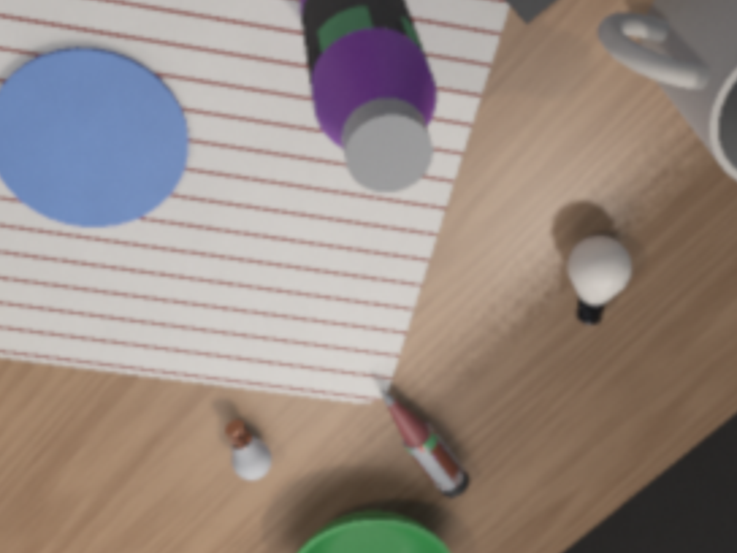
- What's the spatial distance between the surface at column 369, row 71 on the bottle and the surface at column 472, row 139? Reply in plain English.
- About 6.1 in apart.
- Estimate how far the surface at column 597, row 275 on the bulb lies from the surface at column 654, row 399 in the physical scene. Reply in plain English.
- 4.9 in or so.
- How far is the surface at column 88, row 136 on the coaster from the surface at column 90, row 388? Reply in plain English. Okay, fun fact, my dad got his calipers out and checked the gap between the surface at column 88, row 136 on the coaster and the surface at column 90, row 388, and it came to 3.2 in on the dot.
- Based on your figure, 3.2 in.
